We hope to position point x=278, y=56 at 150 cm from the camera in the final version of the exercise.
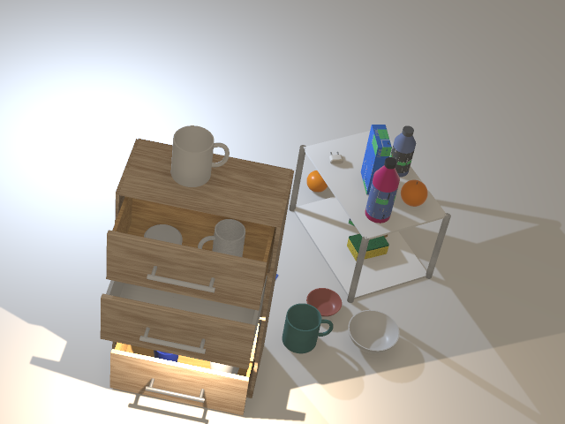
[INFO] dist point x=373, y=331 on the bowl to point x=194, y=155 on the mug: 90 cm
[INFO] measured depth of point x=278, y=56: 390 cm
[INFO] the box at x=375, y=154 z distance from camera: 304 cm
